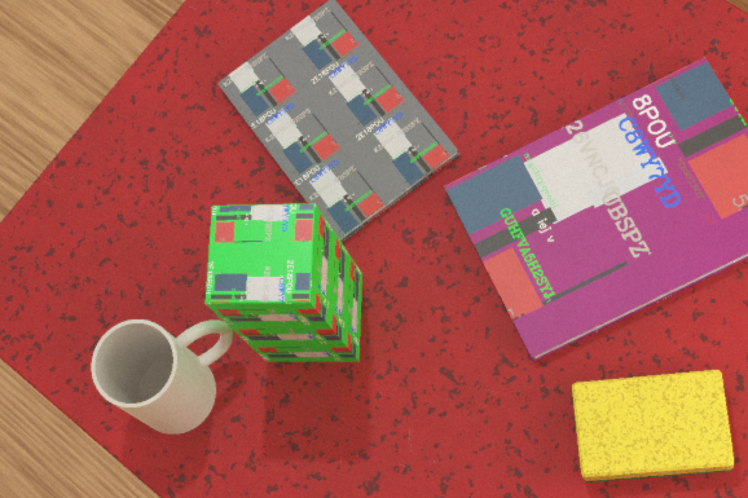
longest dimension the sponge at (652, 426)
The longest visible dimension of the sponge at (652, 426) is 106 mm.

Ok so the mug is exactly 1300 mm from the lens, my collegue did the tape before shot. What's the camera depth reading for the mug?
Seen from the camera, the mug lies at a depth of 1300 mm.

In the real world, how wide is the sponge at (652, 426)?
For the sponge at (652, 426), the width is 72 mm.

